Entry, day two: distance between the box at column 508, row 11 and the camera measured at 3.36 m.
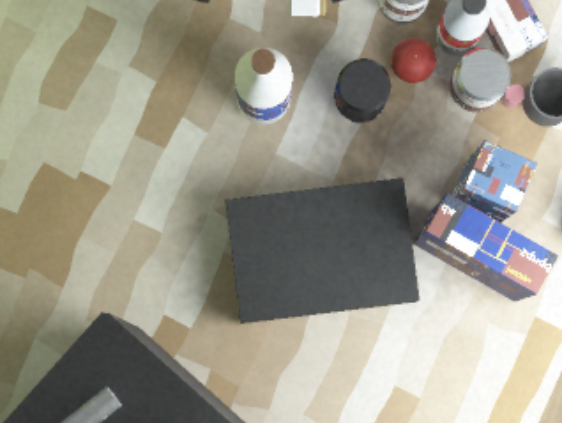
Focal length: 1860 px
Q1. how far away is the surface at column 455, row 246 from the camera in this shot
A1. 3.13 m from the camera.

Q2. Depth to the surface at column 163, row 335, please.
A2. It's 3.4 m away.

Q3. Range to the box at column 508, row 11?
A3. The camera is 3.36 m from the box at column 508, row 11.

